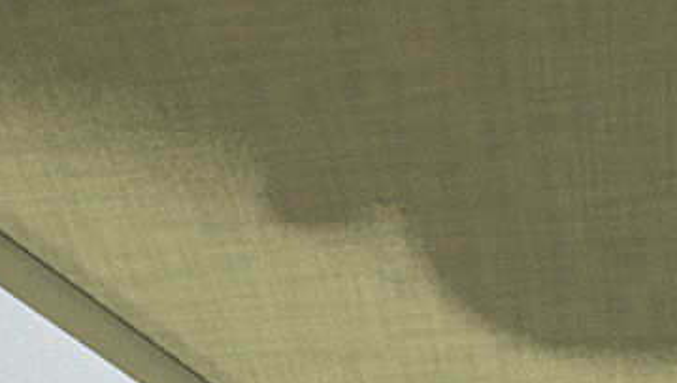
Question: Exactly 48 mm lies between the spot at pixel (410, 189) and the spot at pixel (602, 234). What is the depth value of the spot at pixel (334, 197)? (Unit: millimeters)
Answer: 236 mm.

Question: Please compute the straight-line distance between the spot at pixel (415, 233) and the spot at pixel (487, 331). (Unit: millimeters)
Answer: 36 mm.

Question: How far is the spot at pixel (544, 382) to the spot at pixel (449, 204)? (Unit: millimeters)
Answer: 63 mm.

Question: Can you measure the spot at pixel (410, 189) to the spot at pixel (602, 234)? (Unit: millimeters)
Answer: 48 mm.

